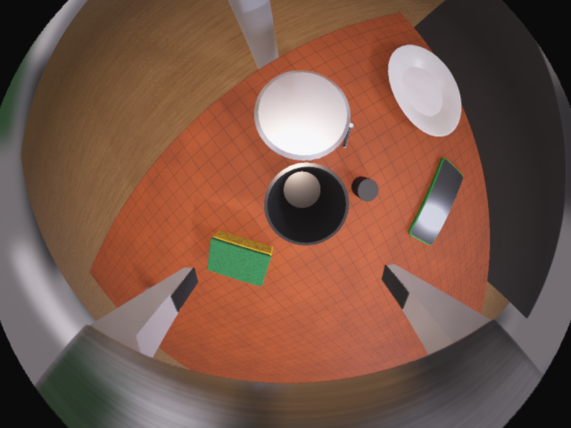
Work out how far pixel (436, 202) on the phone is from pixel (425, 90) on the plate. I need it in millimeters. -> 182 mm
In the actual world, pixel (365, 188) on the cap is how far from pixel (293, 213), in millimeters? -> 95 mm
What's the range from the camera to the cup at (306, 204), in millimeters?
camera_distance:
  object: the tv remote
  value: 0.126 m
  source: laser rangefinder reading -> 254 mm
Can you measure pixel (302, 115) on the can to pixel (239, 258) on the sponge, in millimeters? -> 198 mm
